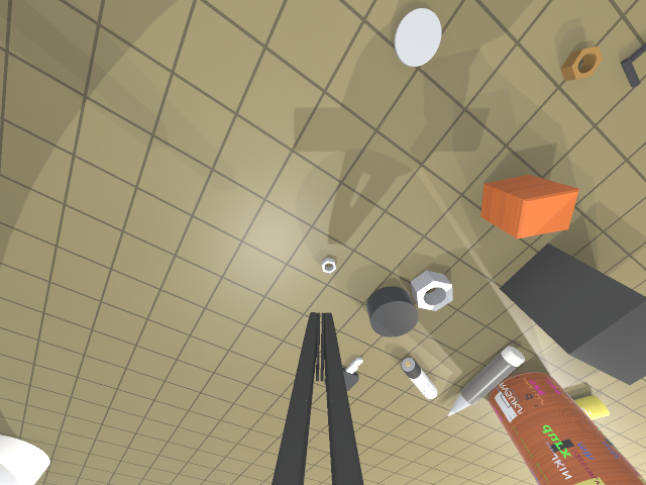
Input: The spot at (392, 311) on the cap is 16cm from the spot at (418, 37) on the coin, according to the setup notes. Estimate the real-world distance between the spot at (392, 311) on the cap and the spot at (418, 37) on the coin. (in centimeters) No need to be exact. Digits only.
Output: 16
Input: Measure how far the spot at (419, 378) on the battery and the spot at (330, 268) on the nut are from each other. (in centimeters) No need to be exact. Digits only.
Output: 14
